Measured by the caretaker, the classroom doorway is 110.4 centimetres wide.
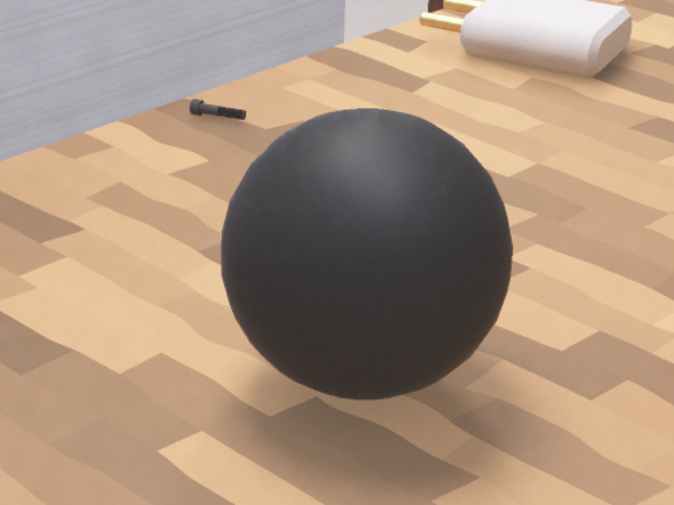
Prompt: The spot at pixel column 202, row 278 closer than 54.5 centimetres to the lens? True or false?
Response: true

